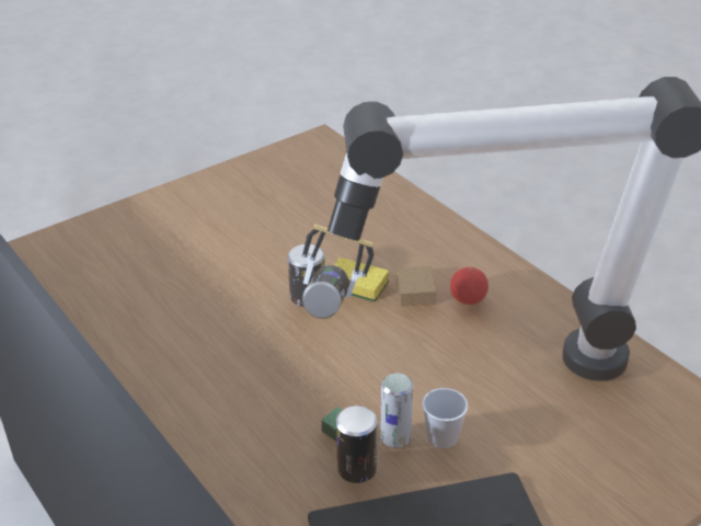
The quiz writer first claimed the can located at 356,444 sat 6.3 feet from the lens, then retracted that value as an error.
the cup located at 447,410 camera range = 5.7 feet
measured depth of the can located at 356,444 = 5.3 feet
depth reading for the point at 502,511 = 5.3 feet
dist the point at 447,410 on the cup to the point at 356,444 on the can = 0.7 feet
